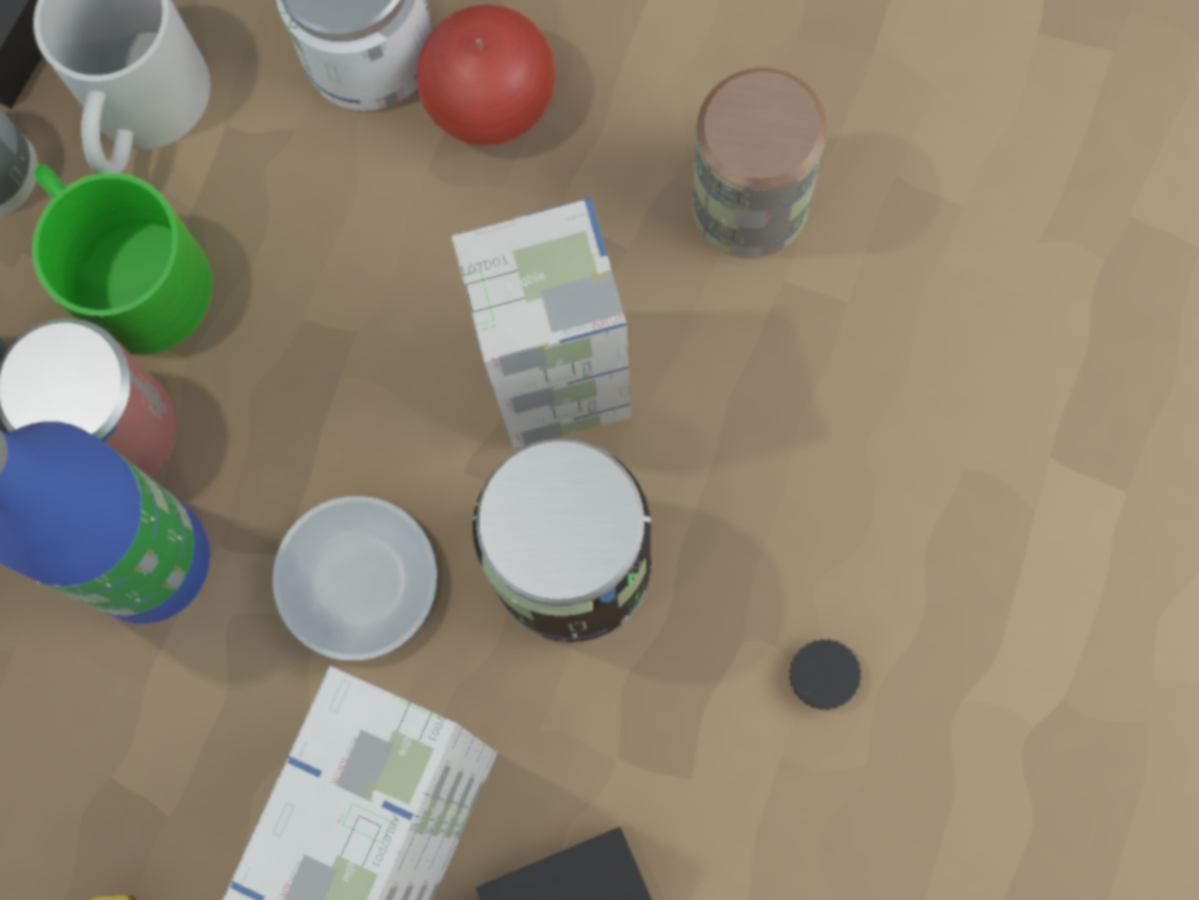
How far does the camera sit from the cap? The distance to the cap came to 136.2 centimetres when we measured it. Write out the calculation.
Depth = 136.2 cm (as stated)
Answer: 136.2 cm
